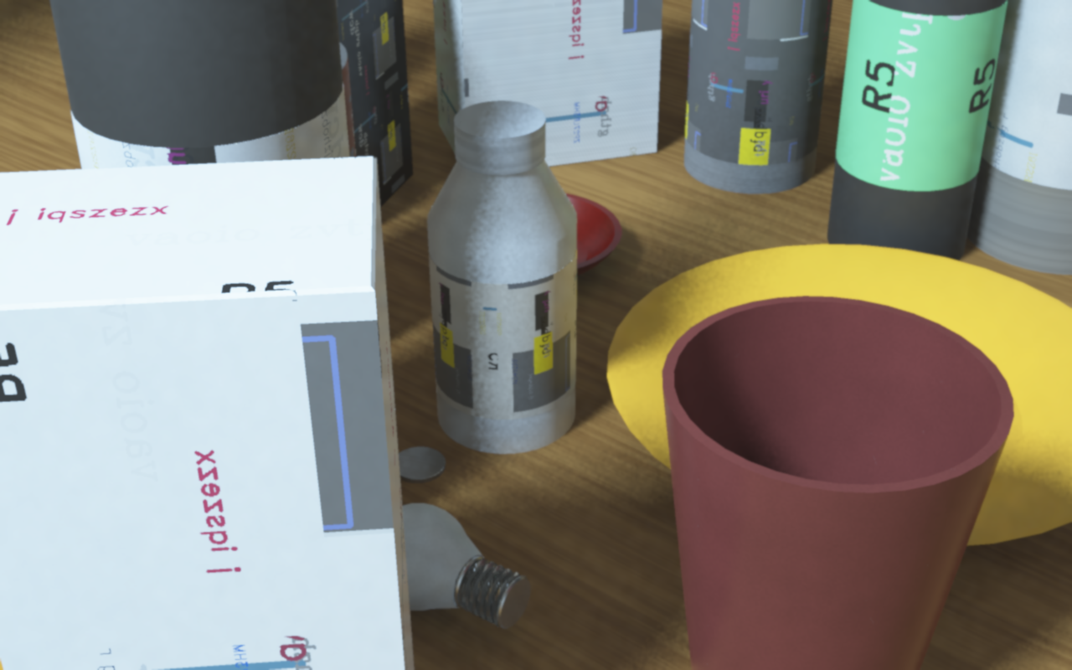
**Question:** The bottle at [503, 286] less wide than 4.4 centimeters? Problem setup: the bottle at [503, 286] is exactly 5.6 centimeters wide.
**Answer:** no

